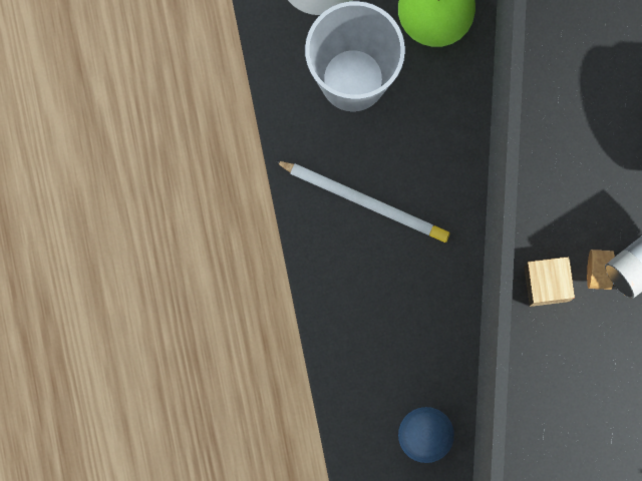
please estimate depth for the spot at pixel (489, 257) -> I'd estimate 1.5 metres.
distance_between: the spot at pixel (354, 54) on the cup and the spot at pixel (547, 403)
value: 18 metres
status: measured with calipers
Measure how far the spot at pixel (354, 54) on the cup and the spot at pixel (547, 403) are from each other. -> Roughly 0.3 metres. The 18 metres figure must have the wrong number or unit.
